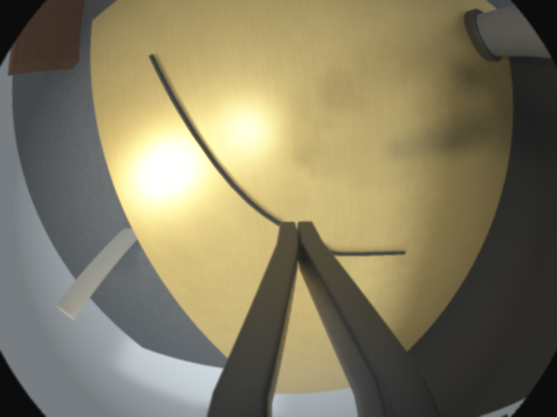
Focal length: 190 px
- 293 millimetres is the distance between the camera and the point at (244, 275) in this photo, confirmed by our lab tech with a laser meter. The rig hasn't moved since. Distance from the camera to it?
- 293 millimetres
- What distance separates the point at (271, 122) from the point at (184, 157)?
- 110 millimetres
